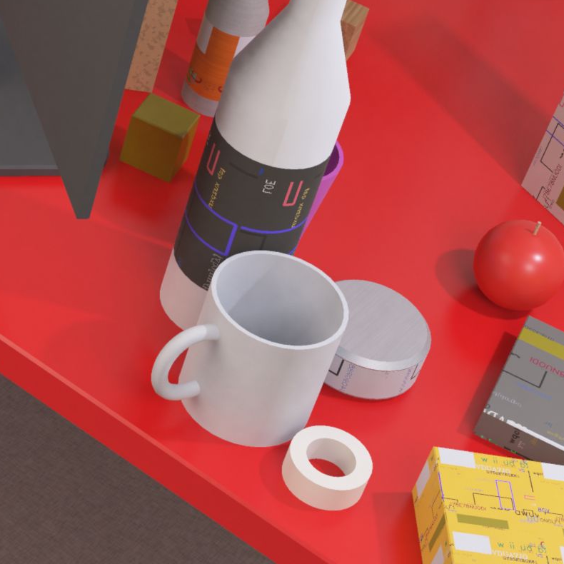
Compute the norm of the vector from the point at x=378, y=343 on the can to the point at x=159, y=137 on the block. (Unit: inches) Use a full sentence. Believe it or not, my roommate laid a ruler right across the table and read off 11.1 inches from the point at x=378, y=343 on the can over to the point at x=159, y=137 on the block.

Between the point at x=378, y=343 on the can and the point at x=159, y=137 on the block, the distance is 11.1 inches.

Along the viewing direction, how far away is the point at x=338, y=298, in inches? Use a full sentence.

Along the camera's viewing axis, the point at x=338, y=298 is 56.7 inches out.

